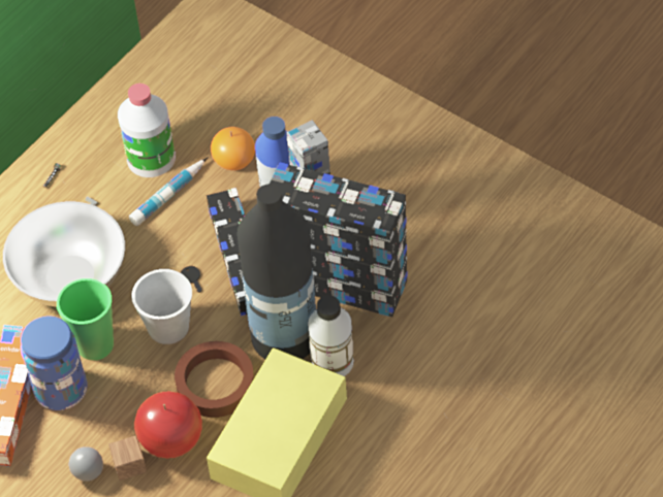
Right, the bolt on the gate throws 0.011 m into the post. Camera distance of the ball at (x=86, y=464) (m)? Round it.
The camera is 2.5 m from the ball at (x=86, y=464).
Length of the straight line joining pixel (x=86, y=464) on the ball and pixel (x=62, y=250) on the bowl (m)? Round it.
0.4 m or so.
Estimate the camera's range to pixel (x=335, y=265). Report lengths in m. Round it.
The depth is 2.6 m.
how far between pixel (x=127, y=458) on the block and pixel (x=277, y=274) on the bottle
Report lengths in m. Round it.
Estimated: 0.3 m.
